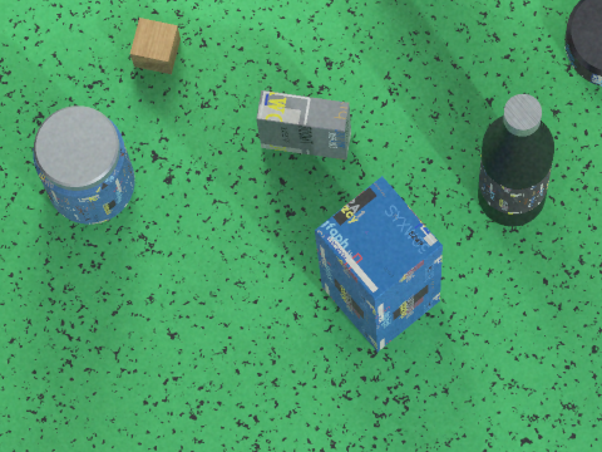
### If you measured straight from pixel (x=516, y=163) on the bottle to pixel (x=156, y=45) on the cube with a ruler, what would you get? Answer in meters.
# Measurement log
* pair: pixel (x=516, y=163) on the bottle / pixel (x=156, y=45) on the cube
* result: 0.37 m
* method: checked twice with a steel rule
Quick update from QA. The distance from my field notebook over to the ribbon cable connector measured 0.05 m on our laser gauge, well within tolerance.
0.37 m.

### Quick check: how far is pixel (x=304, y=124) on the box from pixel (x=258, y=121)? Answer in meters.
Approx. 0.04 m.

